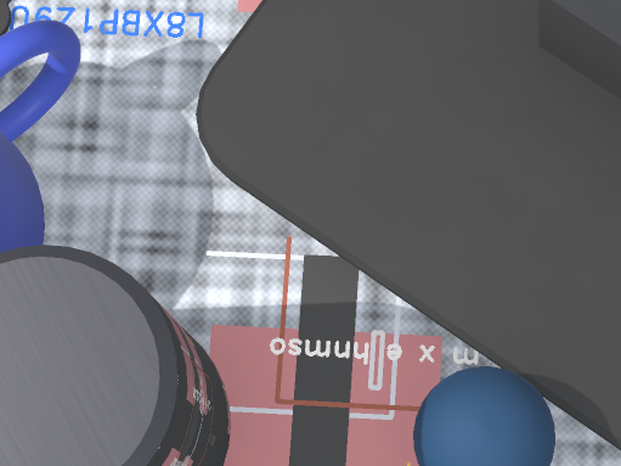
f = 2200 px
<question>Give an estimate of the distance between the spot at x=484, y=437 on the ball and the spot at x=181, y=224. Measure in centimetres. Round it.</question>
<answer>13 cm</answer>
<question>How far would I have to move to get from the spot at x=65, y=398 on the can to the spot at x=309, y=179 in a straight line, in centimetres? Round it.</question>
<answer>14 cm</answer>
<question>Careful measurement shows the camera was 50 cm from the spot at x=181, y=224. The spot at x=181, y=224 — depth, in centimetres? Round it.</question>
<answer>50 cm</answer>
